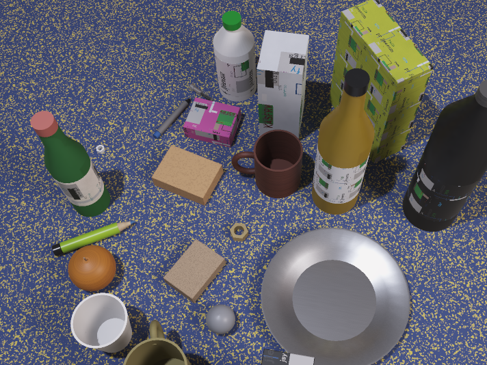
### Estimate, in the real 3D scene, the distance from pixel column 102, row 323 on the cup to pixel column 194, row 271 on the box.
15.6cm.

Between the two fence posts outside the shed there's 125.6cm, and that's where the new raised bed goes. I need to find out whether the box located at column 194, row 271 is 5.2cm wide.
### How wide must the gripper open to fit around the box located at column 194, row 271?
8cm.

